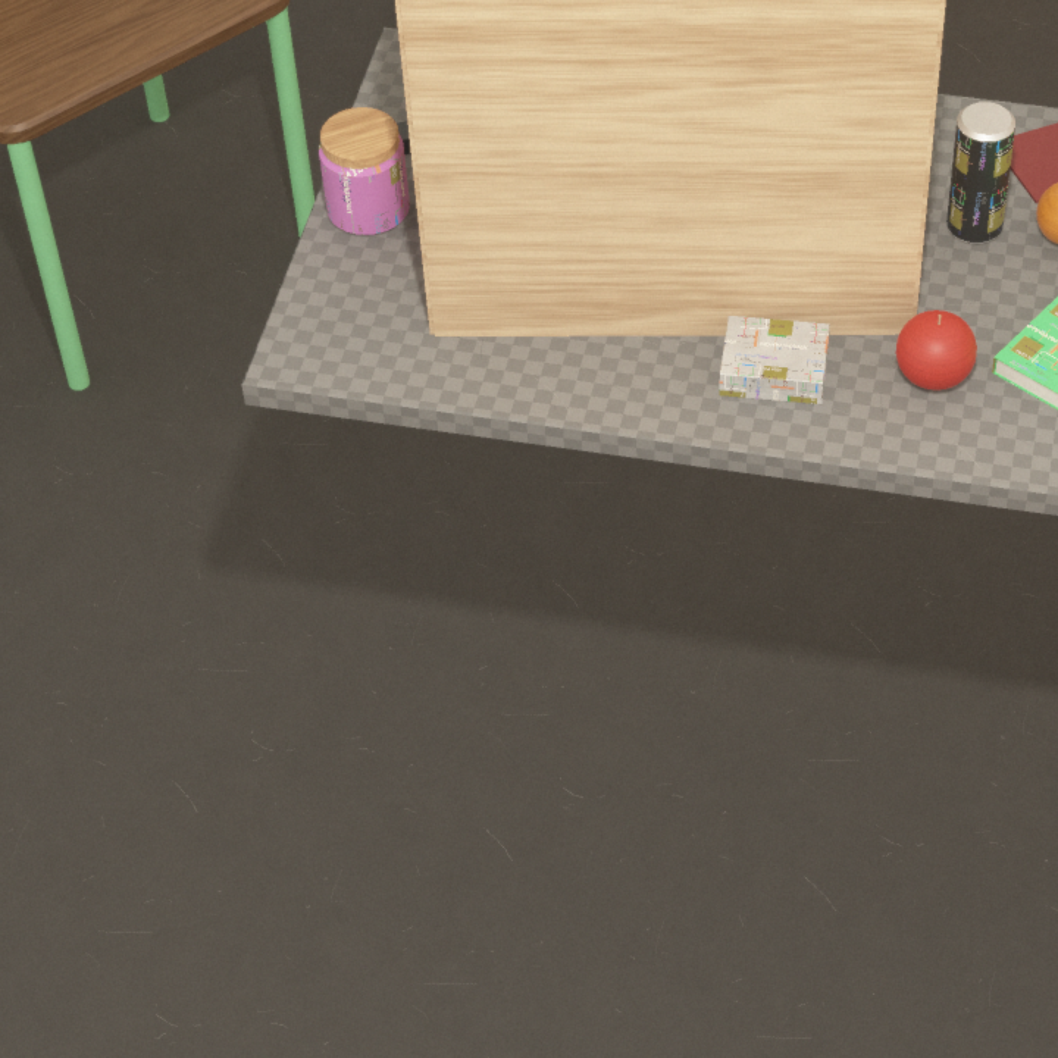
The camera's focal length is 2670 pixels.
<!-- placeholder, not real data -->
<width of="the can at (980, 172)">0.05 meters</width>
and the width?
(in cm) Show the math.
Depth ~ 243.6 cm
Endpoints: (952, 169), (1008, 175)
Apparent size = sqrt((1008 - 952)**2 + (175 - 169)**2) = 56 px
True size = depth * apparent size / focal length = 243.6 * 56 / 2670 = 5.1 cm
